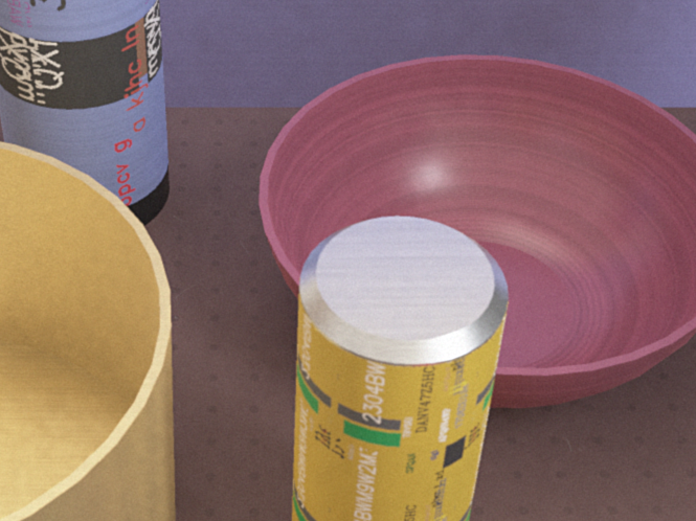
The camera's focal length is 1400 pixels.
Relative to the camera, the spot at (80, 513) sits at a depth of 35.8 centimeters.
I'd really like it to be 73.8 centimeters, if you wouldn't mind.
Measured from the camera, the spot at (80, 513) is 35.8 centimeters away.
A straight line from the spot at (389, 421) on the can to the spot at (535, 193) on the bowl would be 23.1 centimeters long.
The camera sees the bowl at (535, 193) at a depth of 56.3 centimeters.
